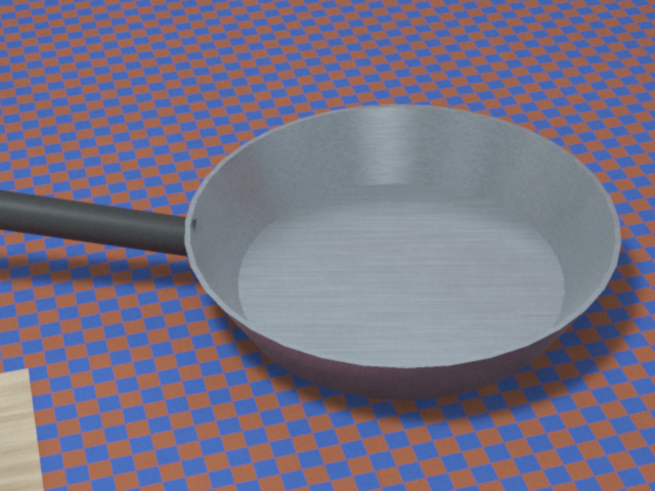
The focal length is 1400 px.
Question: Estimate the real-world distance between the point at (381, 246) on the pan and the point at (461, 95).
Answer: Approx. 18.2cm

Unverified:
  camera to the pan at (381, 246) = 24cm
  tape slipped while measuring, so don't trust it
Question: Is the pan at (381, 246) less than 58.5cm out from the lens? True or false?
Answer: False

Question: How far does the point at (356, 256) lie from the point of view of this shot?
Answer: Approx. 81.6cm

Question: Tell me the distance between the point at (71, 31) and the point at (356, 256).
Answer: Approx. 35cm

